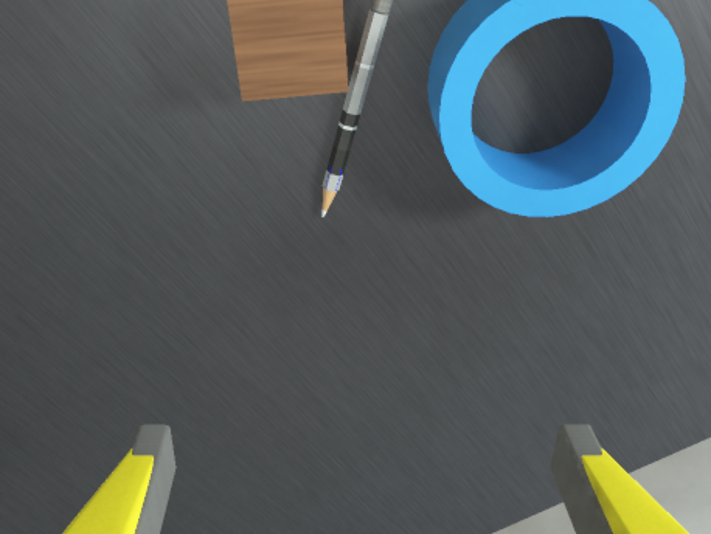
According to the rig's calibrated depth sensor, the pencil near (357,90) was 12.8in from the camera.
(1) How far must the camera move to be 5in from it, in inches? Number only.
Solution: 7.8
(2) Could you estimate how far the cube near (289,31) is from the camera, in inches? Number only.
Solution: 10.9
